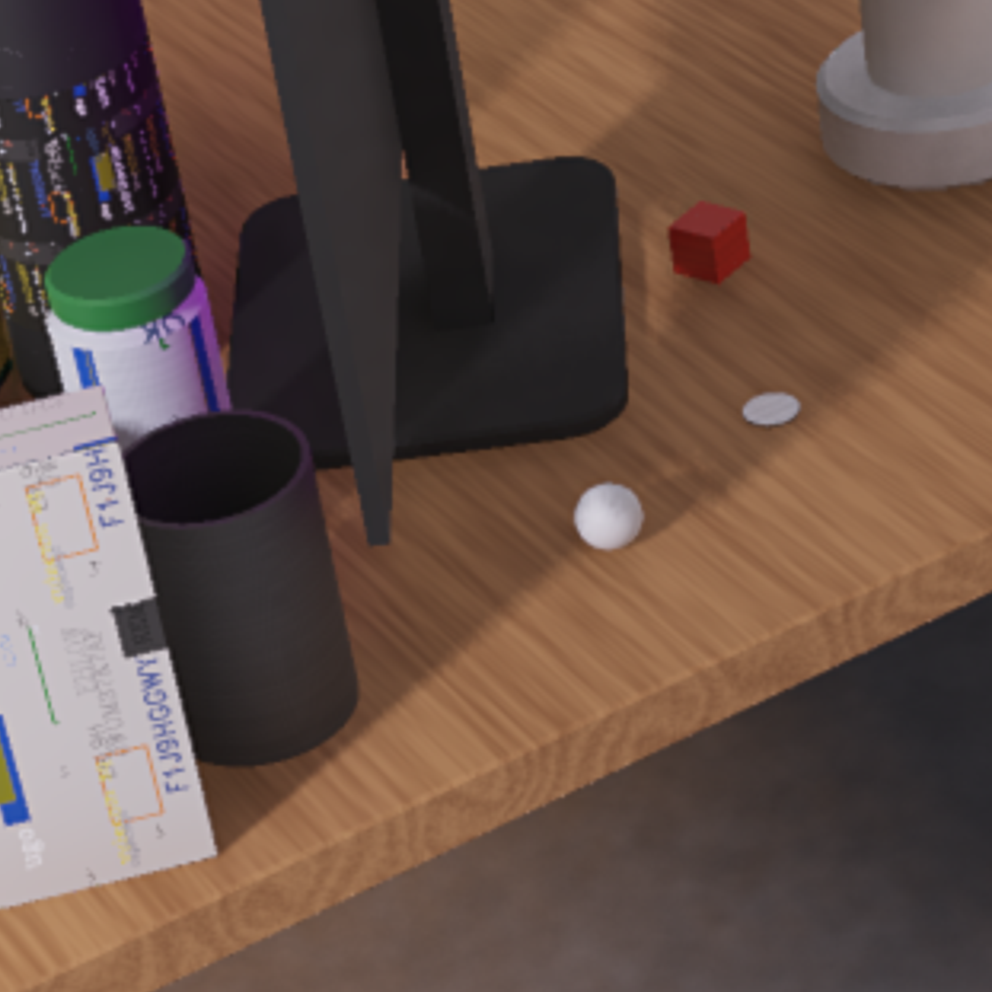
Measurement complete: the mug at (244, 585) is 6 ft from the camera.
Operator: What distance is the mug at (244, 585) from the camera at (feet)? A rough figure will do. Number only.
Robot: 6
